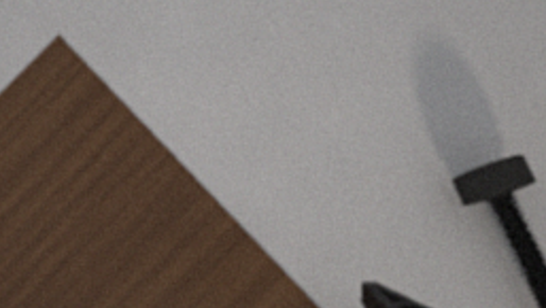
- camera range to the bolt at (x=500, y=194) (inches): 7.9
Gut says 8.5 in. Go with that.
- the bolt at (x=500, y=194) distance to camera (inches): 7.9
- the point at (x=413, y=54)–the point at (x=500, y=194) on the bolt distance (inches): 2.6
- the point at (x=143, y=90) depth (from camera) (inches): 9.5
